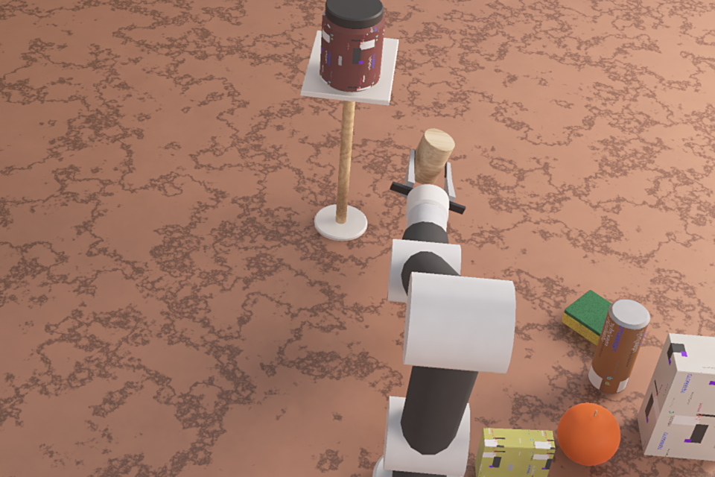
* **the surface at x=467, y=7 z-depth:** 219 centimetres.
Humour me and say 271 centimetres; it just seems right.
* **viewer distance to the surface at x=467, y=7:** 219 centimetres.
